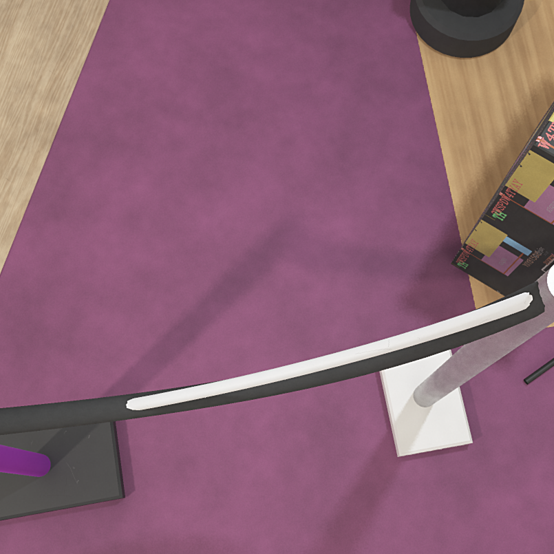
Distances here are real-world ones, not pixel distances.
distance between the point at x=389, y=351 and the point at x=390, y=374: 26.1 cm
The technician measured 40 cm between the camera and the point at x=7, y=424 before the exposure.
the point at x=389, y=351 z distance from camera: 39.1 cm
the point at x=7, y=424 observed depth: 40 cm
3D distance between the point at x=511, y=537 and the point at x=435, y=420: 10.9 cm
